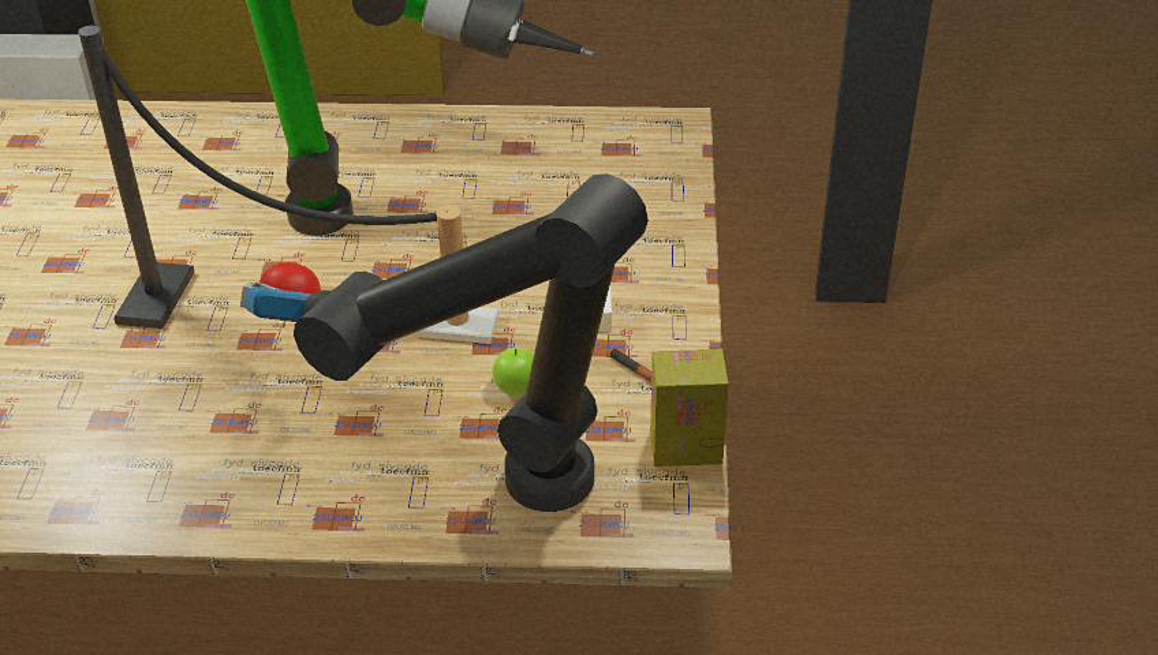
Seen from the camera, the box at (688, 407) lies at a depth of 1.7 metres.
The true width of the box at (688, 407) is 0.08 metres.
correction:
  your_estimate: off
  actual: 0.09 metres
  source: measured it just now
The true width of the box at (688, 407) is 0.09 metres.
